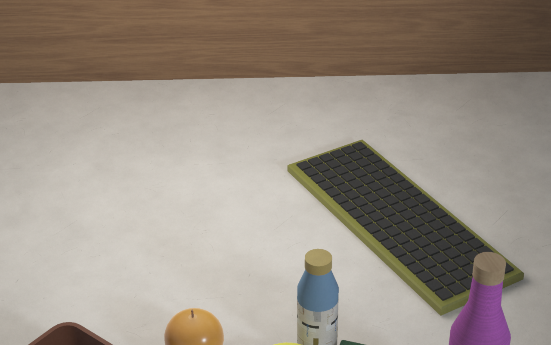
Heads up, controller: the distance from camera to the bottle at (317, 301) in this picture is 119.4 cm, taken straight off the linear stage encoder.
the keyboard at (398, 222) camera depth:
144.9 cm
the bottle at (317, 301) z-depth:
119.4 cm
